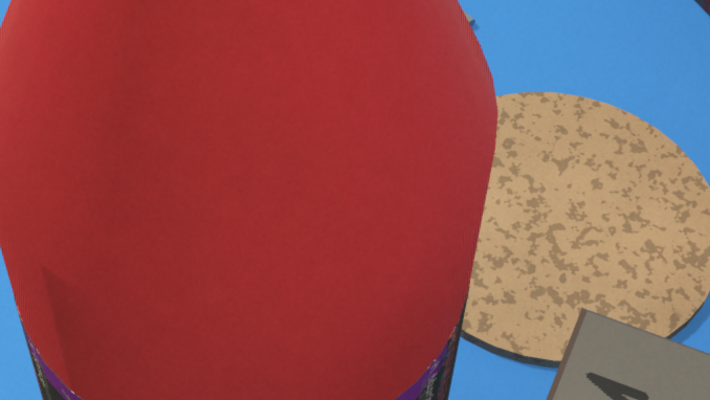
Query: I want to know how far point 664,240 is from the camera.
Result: ~42.3 cm
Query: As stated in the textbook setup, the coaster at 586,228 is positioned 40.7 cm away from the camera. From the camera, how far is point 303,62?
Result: ~16.5 cm
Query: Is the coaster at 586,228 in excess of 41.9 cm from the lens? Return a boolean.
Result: false
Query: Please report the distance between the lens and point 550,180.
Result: ~41.6 cm
